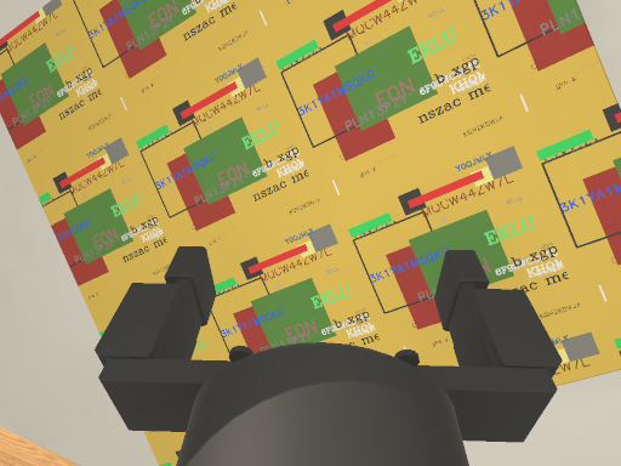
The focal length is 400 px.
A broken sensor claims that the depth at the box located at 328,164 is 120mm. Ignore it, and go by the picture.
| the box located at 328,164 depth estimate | 155mm. |
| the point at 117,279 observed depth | 187mm. |
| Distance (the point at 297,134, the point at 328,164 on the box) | 17mm. |
